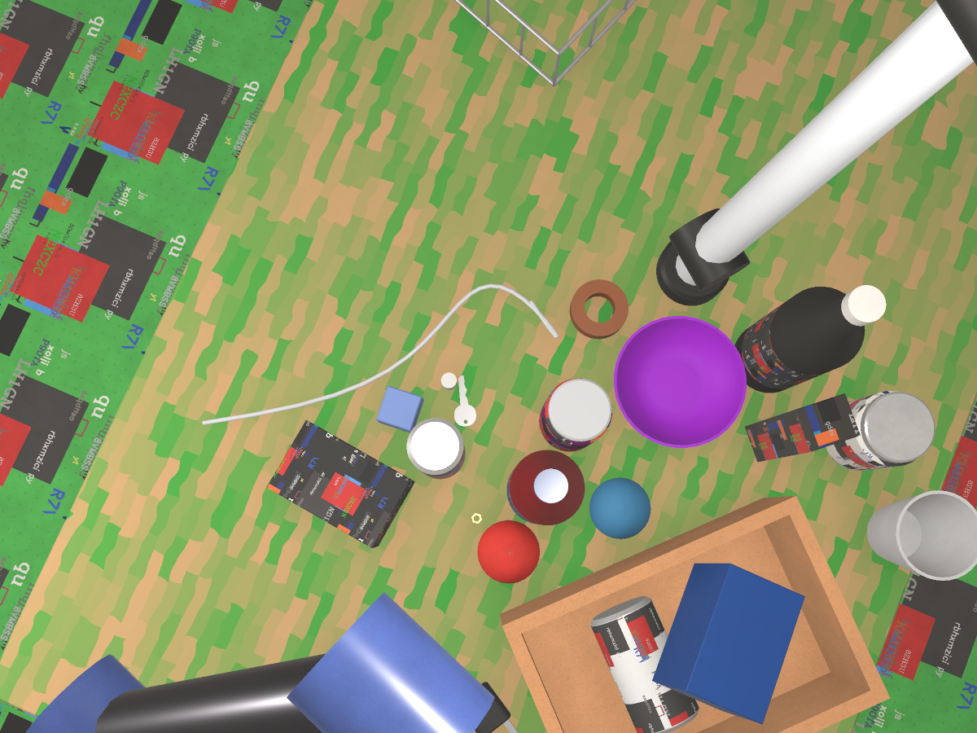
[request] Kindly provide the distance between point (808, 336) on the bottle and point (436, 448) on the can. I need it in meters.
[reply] roughly 0.35 m
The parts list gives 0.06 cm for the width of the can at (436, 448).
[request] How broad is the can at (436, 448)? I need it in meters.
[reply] Roughly 0.06 m. The 0.06 cm figure must have the wrong number or unit.
